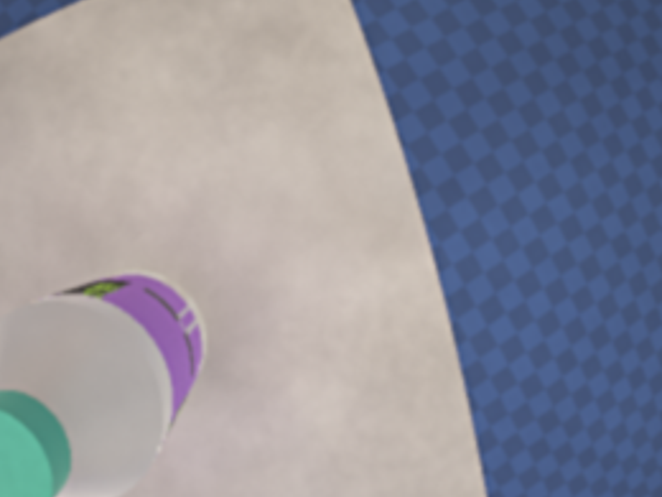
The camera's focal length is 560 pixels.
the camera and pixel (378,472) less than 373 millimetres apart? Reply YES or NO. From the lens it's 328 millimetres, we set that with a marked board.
YES
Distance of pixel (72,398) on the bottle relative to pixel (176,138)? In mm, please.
188
